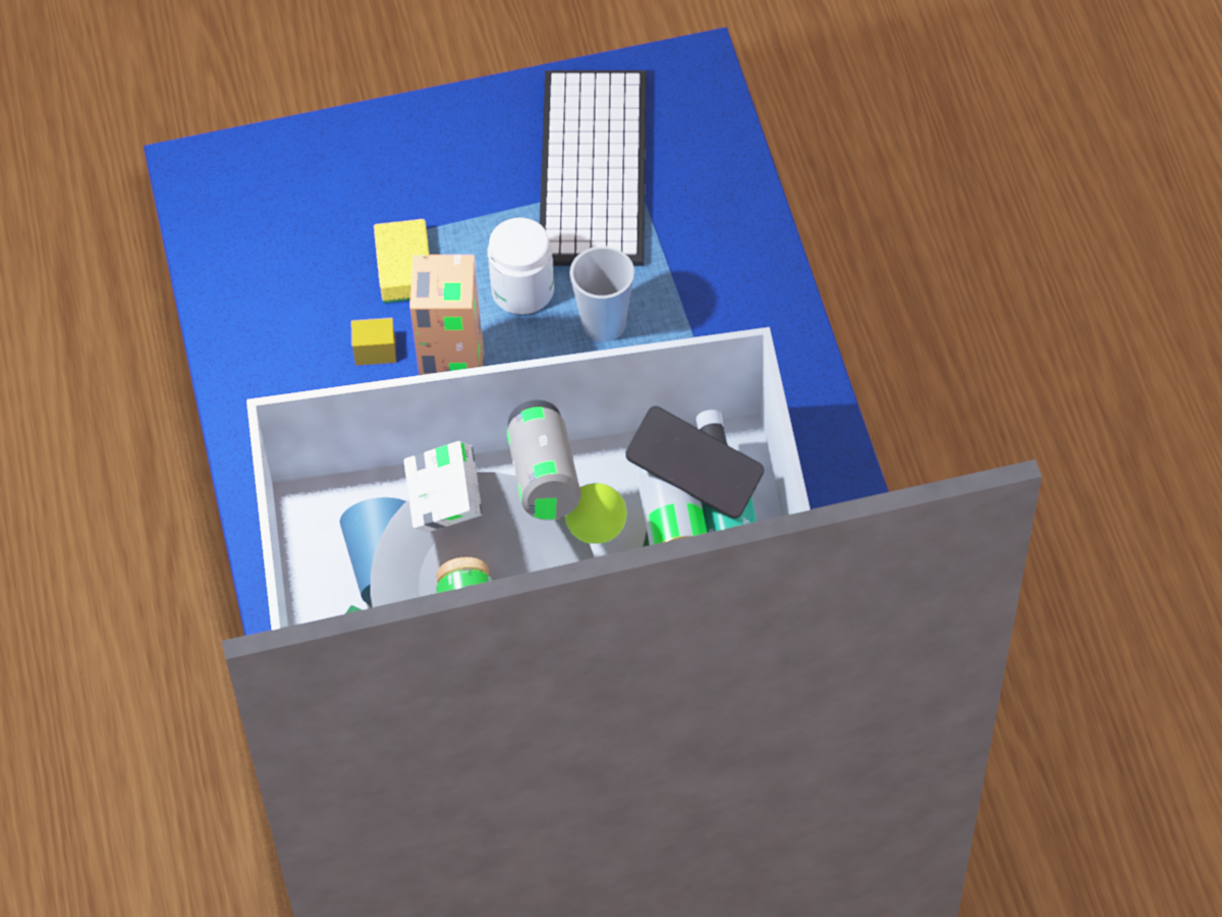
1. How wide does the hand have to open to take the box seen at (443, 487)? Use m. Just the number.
0.08
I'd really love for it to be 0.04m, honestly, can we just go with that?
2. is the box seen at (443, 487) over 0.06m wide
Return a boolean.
True
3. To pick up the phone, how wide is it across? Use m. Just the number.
0.07
